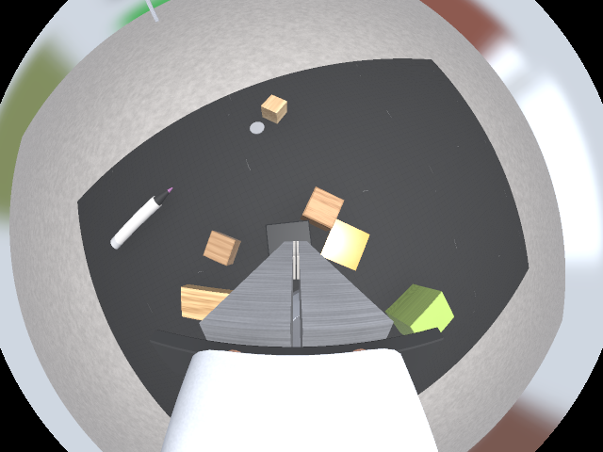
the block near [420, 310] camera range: 18.3 cm.
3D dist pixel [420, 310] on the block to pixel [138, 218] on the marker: 36.2 cm.
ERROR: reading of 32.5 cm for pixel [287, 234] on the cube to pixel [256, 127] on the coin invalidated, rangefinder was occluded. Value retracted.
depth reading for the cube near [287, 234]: 19.3 cm.
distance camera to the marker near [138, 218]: 20.7 cm.
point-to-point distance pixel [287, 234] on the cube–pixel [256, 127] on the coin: 15.6 cm.
